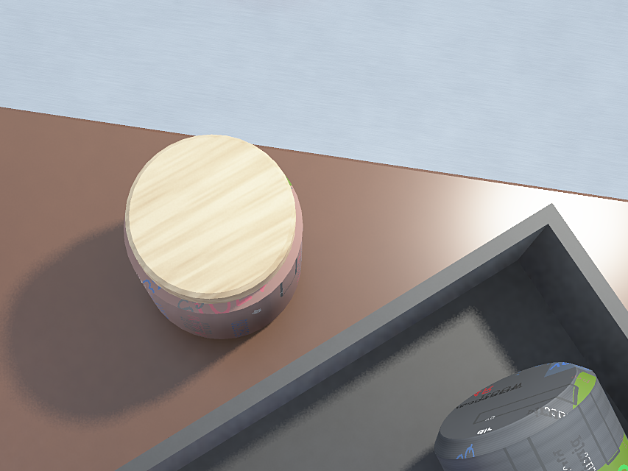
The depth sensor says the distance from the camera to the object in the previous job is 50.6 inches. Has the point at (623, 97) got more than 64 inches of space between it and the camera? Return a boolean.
false

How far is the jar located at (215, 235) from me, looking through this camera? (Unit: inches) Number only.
19.2

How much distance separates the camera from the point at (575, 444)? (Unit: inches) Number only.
17.9

